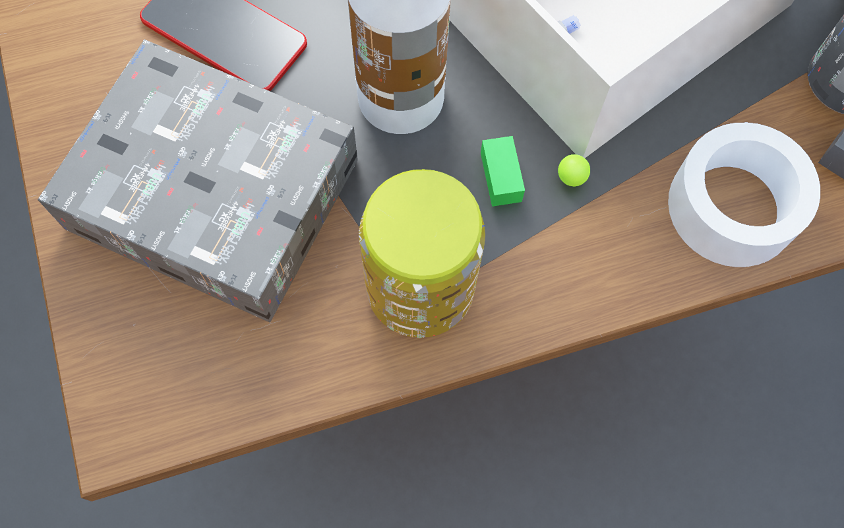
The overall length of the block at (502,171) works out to 5.6 centimetres.
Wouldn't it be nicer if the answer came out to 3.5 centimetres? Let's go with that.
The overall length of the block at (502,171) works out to 5.6 centimetres.
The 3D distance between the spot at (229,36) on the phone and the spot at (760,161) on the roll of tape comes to 47.3 centimetres.
